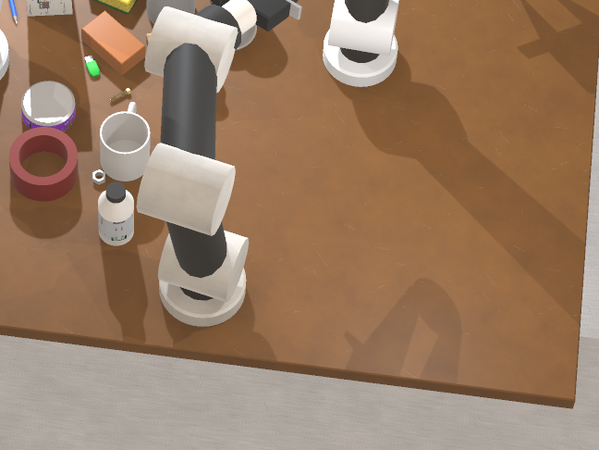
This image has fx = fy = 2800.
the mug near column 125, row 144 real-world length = 11 cm
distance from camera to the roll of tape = 437 cm
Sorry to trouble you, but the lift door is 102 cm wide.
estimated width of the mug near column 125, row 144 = 8 cm
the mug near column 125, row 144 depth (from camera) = 439 cm
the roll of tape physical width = 10 cm
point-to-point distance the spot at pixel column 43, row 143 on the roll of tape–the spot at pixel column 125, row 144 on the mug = 13 cm
